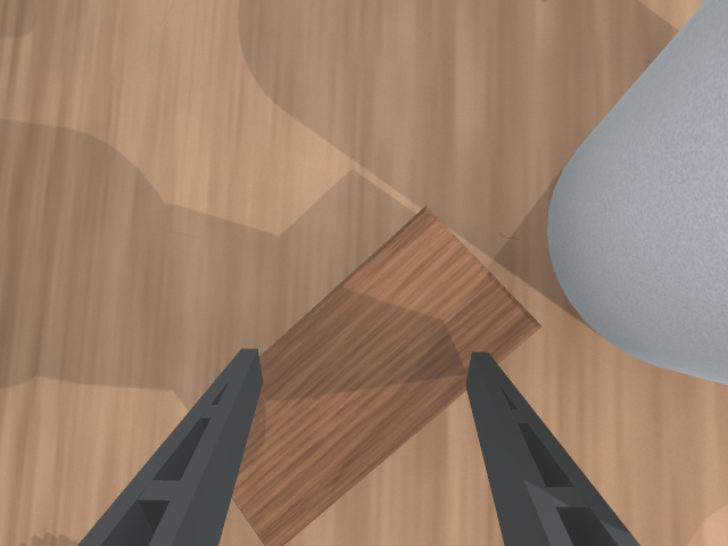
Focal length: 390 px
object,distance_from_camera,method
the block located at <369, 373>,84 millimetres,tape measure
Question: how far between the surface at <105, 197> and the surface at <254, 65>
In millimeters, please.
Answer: 62

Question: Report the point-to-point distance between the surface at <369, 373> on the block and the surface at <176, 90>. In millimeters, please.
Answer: 105

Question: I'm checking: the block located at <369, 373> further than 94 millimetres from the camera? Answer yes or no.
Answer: no

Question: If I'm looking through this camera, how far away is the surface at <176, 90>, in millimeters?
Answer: 121

